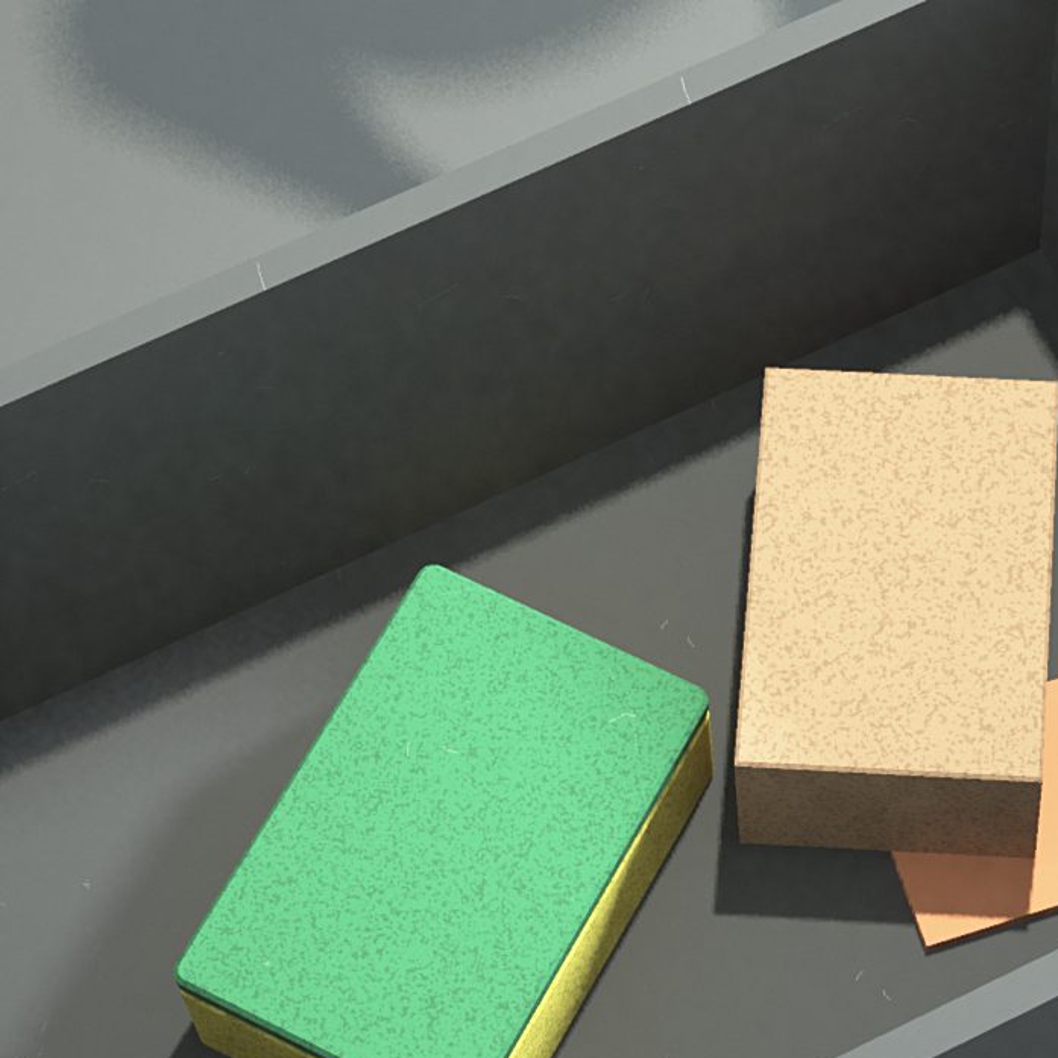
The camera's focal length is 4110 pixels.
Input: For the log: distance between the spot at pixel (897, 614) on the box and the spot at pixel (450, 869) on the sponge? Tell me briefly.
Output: Looks like 103 millimetres.
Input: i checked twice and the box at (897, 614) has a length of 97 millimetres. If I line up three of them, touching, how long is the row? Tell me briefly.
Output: That would be 291 millimetres.
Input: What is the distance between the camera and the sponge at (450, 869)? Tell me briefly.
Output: The camera is 806 millimetres from the sponge at (450, 869).
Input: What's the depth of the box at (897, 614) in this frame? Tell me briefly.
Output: The depth is 821 millimetres.
